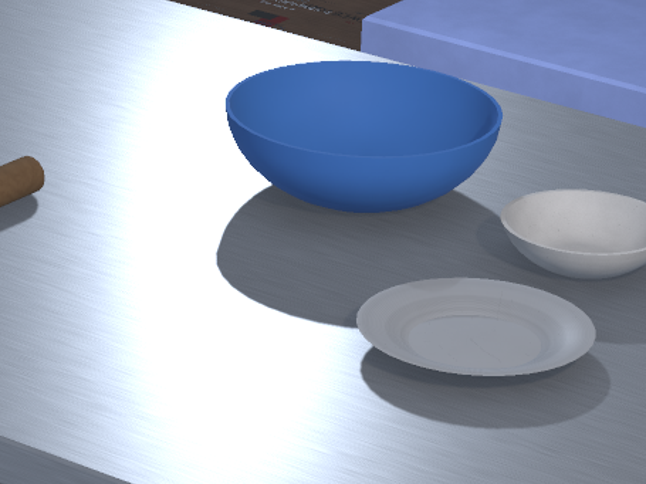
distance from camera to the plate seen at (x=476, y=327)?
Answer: 2.02 m
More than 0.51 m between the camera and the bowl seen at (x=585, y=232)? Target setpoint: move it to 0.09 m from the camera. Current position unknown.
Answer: yes
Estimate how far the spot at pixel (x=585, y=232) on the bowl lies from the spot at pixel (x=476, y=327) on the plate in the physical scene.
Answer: 0.17 m
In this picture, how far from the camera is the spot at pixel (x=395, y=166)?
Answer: 2.12 m
